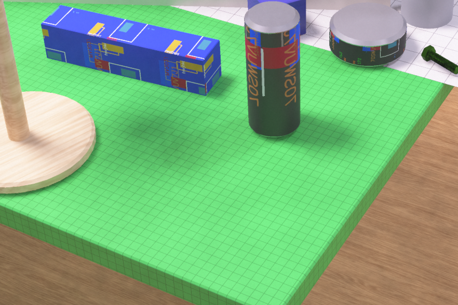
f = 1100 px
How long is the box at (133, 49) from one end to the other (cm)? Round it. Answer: 20 centimetres.
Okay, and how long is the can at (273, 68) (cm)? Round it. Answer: 14 centimetres.
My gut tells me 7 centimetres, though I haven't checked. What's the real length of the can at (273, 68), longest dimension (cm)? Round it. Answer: 14 centimetres.
